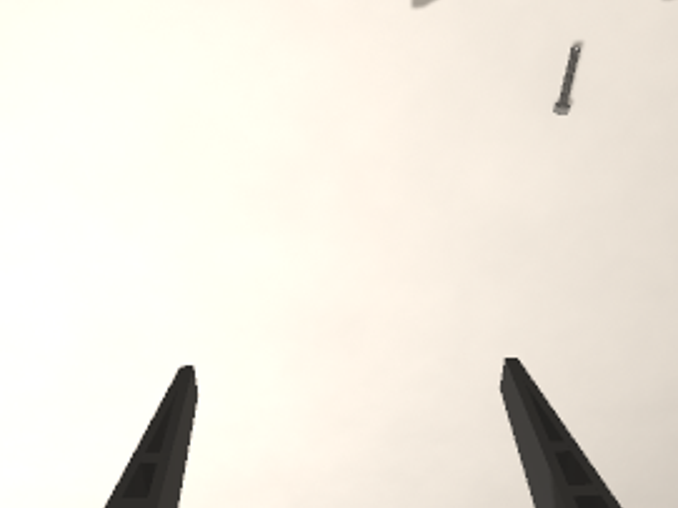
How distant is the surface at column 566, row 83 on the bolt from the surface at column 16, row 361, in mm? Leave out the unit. 300
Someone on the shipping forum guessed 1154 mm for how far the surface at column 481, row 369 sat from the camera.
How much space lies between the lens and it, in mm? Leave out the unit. 364
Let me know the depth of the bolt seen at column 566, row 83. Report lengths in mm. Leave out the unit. 261
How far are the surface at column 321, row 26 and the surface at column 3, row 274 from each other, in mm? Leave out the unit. 190
